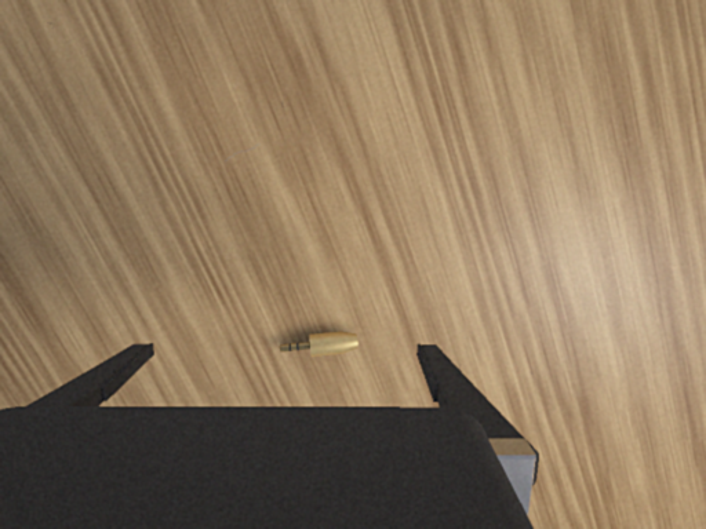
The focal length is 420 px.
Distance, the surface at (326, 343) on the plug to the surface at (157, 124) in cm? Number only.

11.5

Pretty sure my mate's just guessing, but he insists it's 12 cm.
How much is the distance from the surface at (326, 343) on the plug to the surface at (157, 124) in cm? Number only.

11.5

